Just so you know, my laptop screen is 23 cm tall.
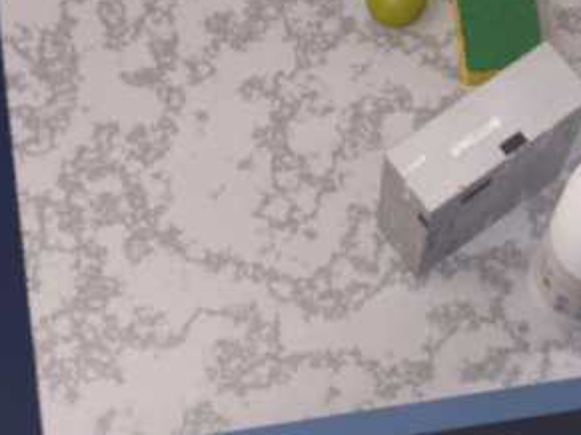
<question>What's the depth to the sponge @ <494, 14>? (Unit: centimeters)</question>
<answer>141</answer>
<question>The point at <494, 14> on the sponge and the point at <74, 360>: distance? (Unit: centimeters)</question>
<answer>48</answer>
